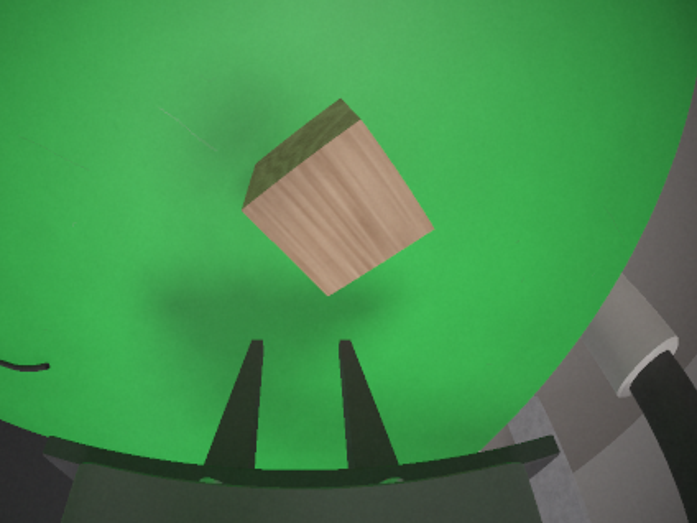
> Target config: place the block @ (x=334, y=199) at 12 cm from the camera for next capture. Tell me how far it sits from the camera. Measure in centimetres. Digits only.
9.2
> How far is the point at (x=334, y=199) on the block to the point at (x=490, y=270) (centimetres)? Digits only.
10.9
